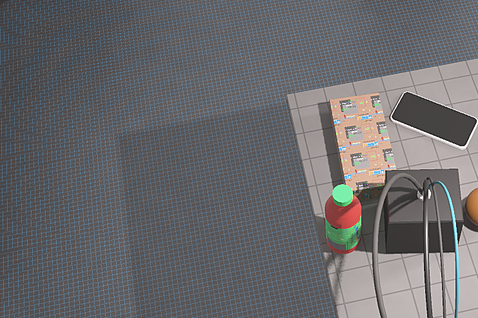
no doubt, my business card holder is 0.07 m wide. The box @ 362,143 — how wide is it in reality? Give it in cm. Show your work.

Depth ≈ 146.5 cm
Endpoints: (338, 151), (389, 141)
Size in pixels = sqrt((389 - 338)^2 + (151 - 141)^2) = 52 px
Focal length ≈ 870 px
Real size = depth * size in pixels / focal length = 146.5 * 52 / 870 = 8.8 cm
